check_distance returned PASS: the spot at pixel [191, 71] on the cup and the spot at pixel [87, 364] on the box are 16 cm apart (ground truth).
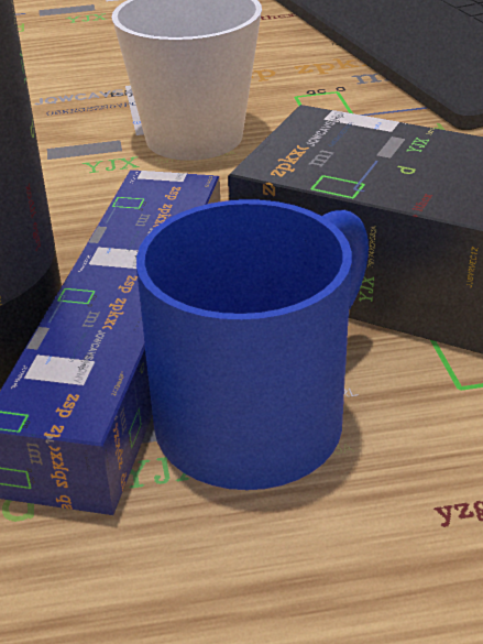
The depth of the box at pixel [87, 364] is 25 cm.
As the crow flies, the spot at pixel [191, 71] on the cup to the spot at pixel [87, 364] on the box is 16 cm.
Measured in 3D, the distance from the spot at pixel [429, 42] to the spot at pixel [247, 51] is 13 cm.
